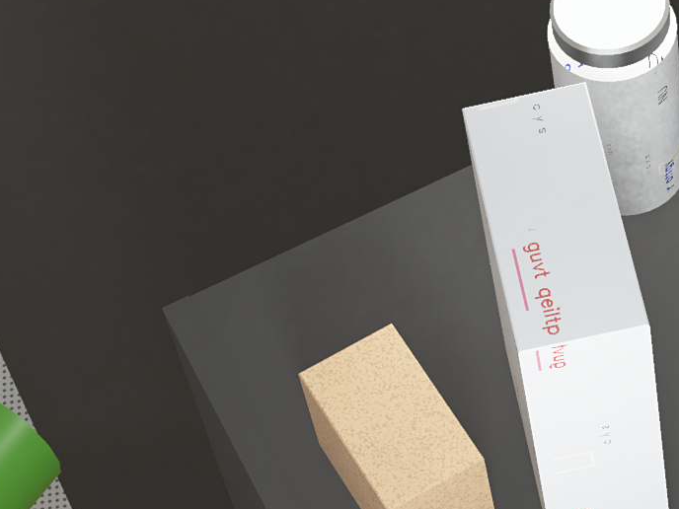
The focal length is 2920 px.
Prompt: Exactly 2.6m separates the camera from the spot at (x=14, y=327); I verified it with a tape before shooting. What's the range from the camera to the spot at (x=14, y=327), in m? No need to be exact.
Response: 2.6m

